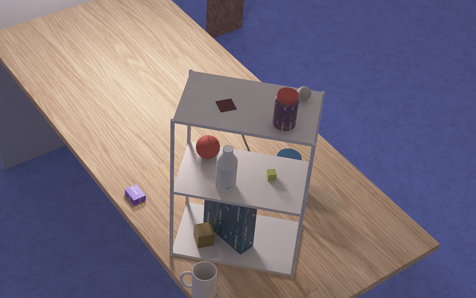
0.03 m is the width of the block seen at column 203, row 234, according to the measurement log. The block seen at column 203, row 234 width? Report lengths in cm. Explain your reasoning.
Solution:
Actual span = 3.0 cm (from the question)
No estimate is needed, so the answer is 3.0 cm.
